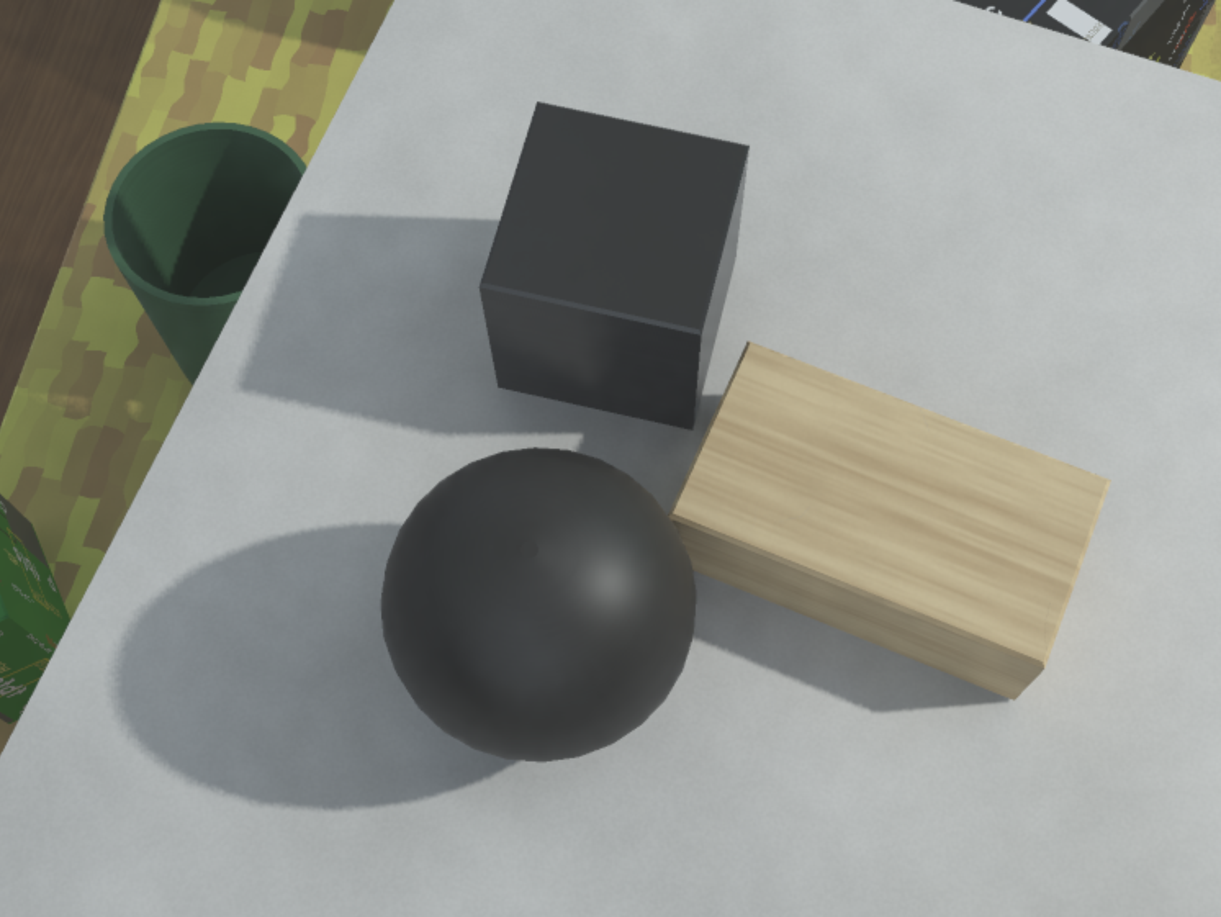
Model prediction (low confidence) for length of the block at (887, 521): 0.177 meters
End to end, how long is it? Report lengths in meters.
0.072 meters

